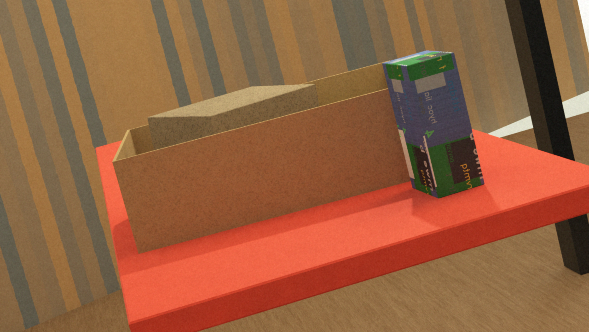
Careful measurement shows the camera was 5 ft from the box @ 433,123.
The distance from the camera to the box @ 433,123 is 5 ft.
